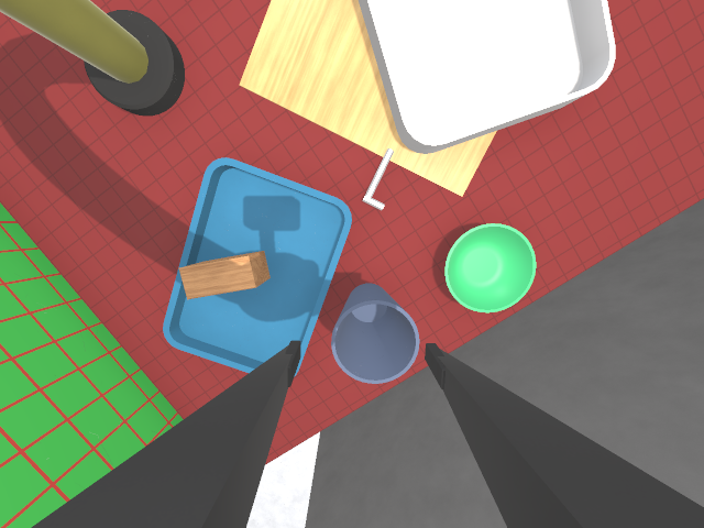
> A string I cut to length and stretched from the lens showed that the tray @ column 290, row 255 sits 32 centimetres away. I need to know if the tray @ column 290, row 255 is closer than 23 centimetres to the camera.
Nope
